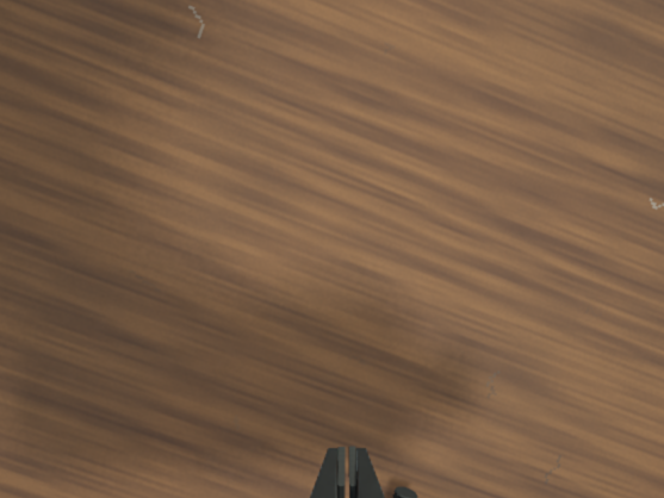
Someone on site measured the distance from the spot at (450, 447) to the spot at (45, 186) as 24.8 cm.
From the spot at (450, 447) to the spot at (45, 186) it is 24.8 cm.
